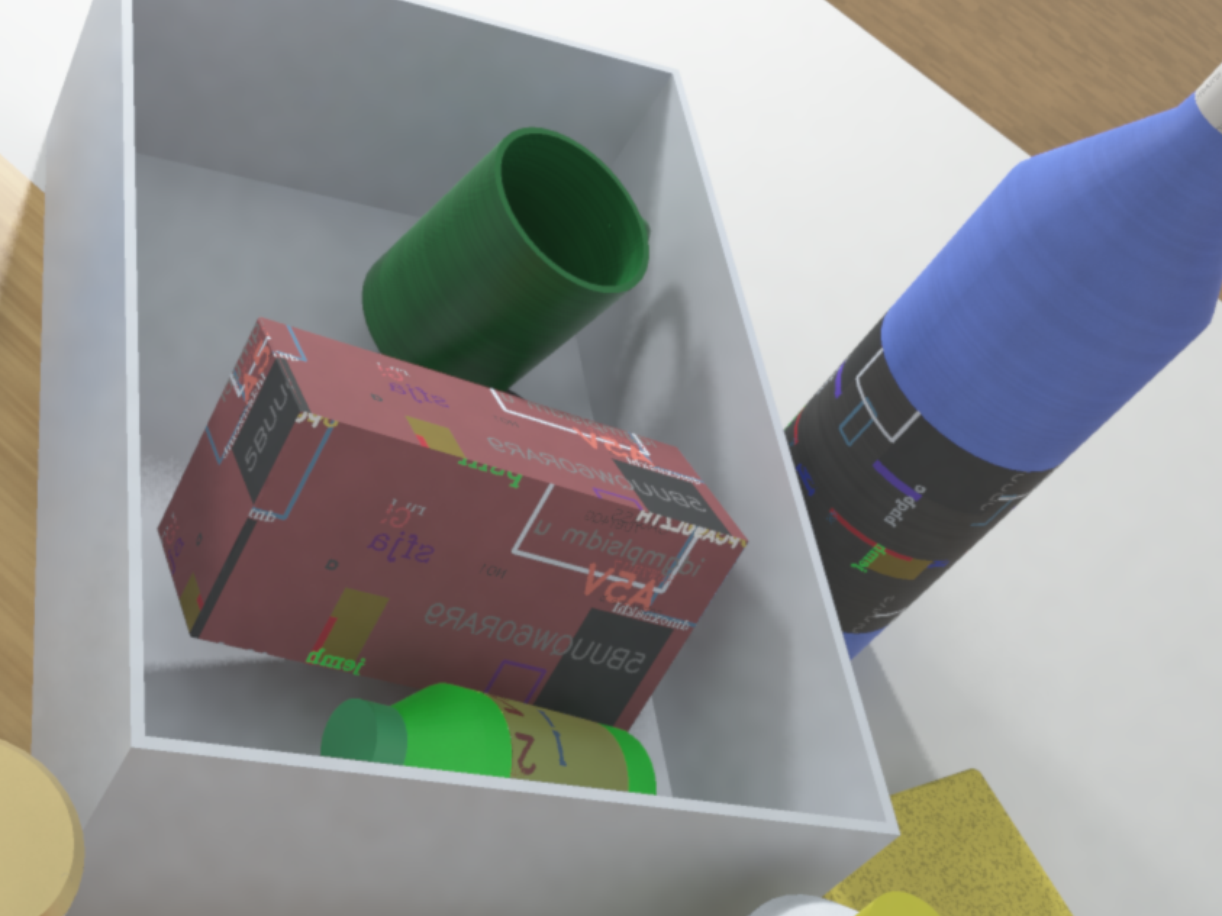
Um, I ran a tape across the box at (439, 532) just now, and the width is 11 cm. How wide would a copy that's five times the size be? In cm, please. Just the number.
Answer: 55
